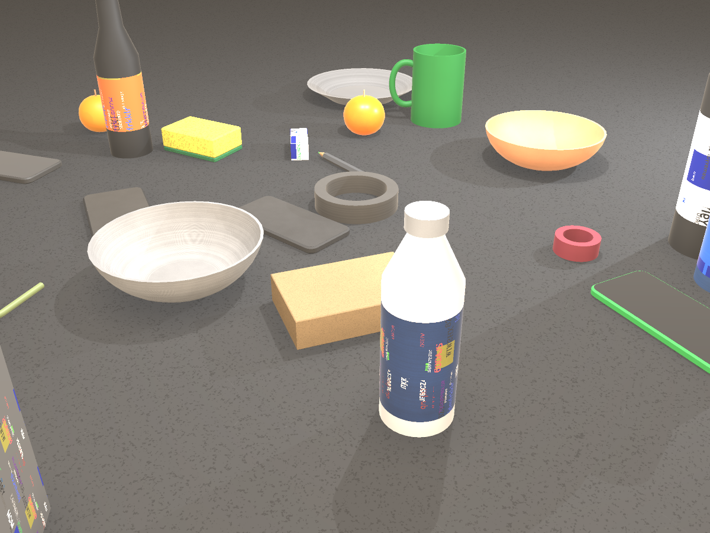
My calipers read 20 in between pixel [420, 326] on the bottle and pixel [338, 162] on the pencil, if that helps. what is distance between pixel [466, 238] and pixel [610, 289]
6.5 in
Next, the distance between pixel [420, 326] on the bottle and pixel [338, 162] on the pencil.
20 in
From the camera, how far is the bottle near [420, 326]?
18 in
